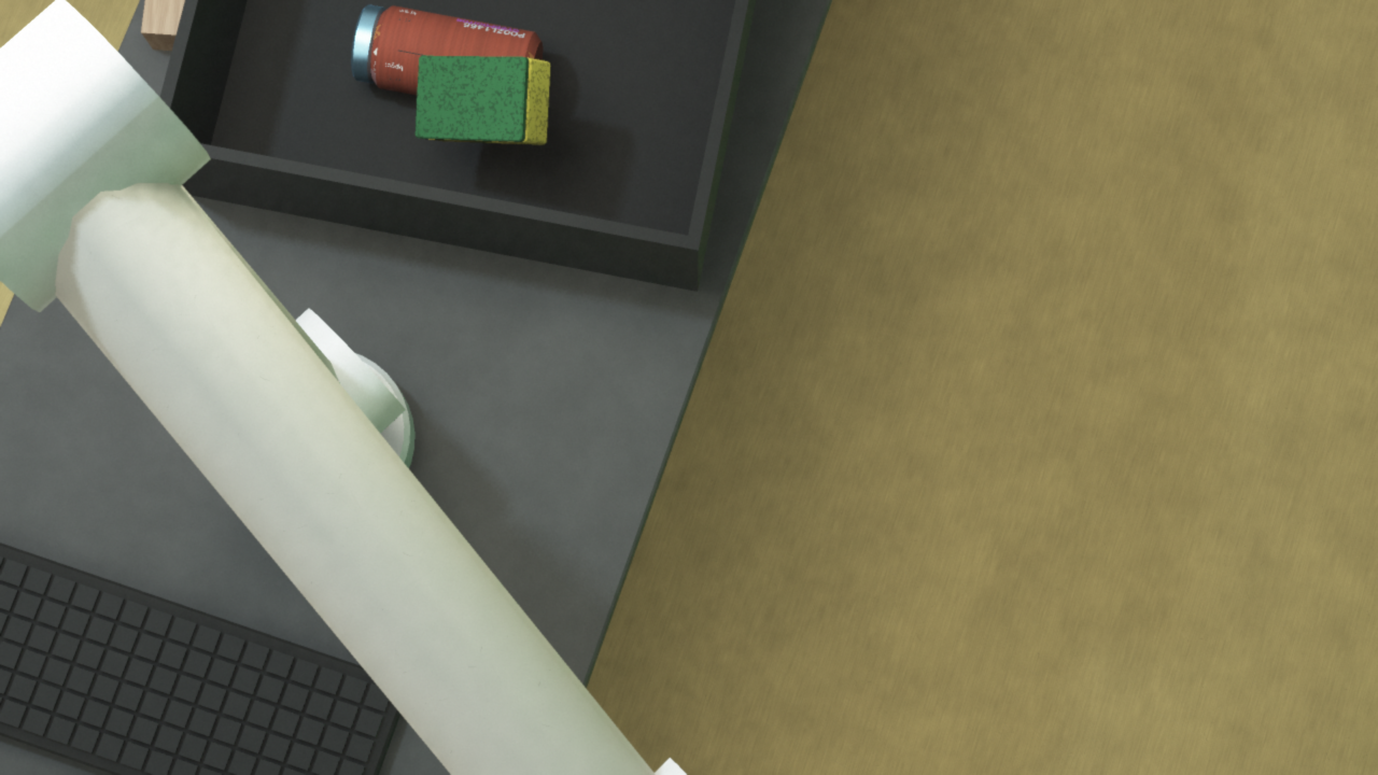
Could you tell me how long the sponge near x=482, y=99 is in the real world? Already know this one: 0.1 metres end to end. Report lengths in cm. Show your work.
Physical size = 10.0 cm (given)
There's nothing to calculate: the length is 10.0 cm.
